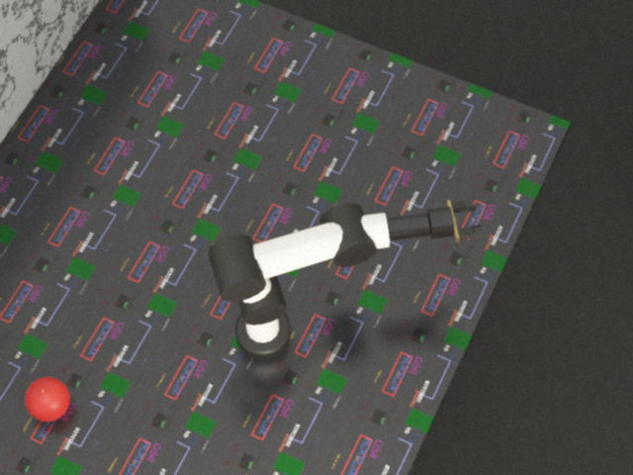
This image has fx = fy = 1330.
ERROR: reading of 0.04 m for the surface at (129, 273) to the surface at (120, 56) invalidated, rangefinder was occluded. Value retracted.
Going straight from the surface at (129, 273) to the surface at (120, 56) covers 0.52 m.
